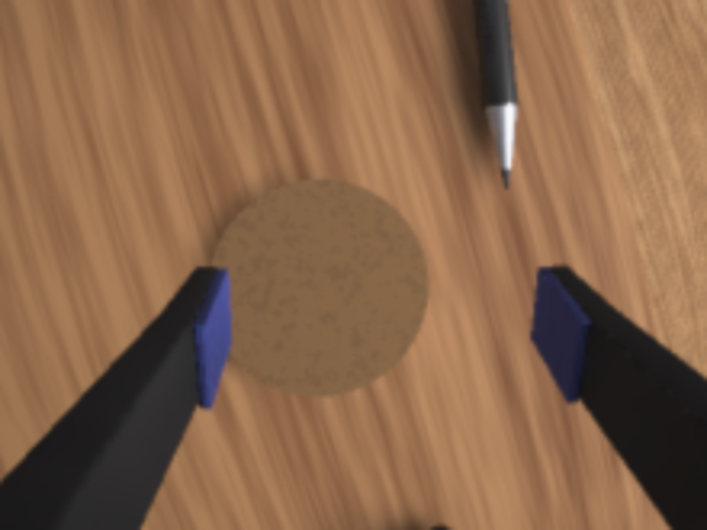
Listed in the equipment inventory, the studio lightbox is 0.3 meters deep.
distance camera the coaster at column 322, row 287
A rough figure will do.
about 0.31 meters
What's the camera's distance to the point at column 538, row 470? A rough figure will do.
about 0.34 meters
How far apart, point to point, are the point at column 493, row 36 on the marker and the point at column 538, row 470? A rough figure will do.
about 0.22 meters
